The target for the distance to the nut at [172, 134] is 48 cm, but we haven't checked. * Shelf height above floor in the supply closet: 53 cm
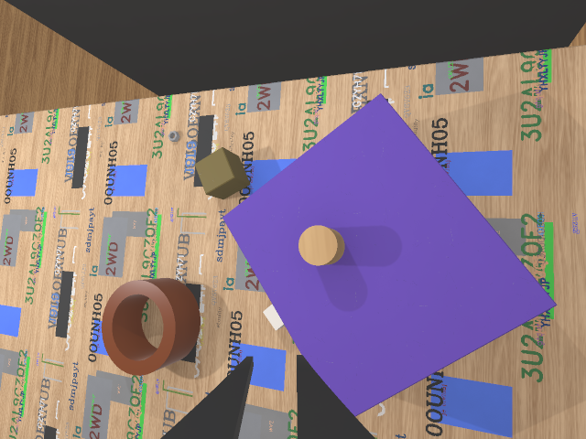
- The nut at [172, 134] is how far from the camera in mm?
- 477mm
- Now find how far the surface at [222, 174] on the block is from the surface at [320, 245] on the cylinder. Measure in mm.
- 179mm
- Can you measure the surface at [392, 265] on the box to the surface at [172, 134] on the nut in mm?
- 349mm
